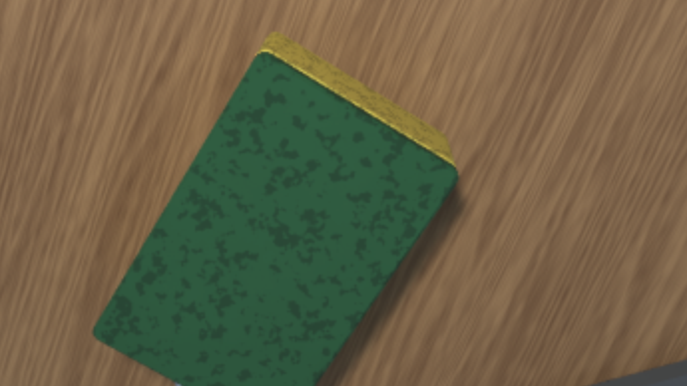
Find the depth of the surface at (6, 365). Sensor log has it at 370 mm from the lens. 370 mm
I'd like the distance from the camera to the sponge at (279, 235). 302 mm
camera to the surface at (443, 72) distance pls 329 mm
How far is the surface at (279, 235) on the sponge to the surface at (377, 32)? 80 mm
